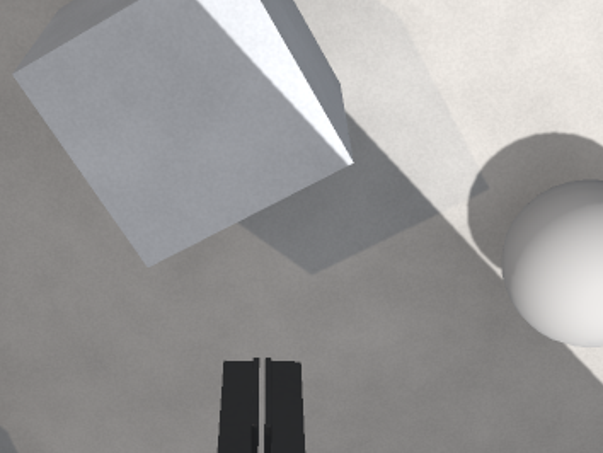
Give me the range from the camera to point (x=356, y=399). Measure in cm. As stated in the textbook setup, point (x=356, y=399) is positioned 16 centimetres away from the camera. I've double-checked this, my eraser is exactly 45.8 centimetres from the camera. 16 centimetres from the camera.
